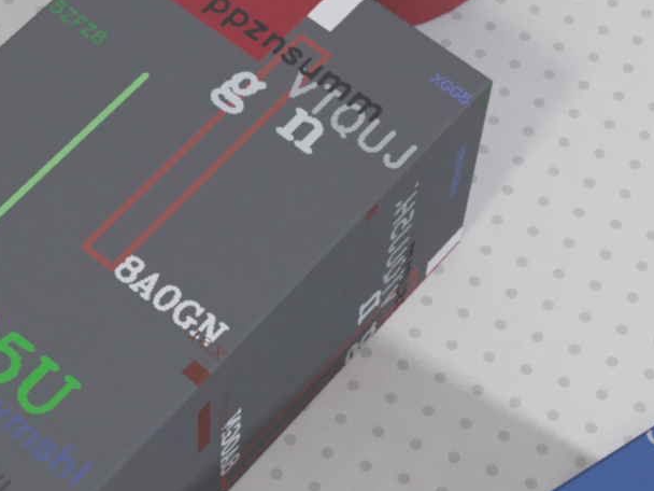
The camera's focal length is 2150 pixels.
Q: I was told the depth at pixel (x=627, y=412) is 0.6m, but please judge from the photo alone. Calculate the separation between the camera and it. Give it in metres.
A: 0.451m
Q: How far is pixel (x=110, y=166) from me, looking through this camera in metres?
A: 0.4m
